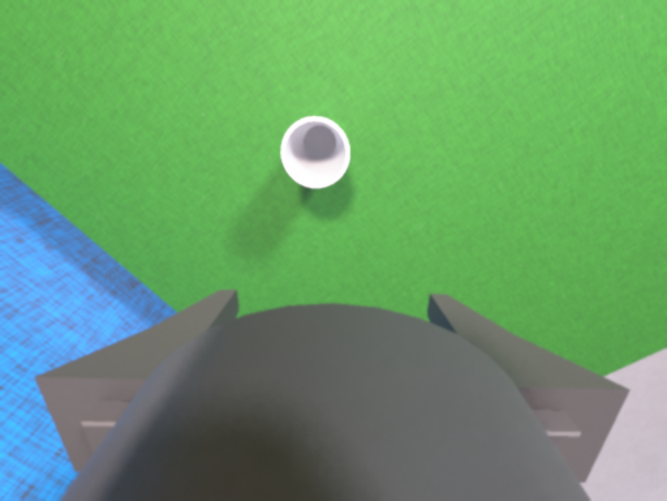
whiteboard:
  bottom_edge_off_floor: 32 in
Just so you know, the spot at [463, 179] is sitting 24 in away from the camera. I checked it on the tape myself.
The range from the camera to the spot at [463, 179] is 24 in.
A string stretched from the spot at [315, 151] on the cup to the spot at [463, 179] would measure 11 in.
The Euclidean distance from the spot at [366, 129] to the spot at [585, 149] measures 16 in.
